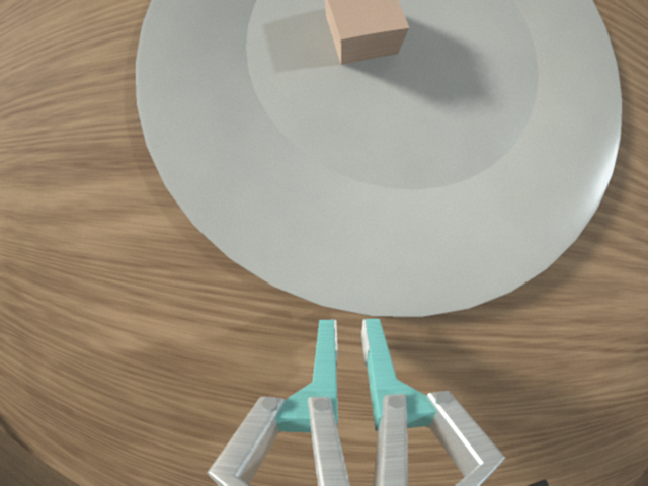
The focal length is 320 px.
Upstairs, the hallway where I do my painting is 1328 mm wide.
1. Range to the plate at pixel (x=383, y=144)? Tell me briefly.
121 mm from the camera.
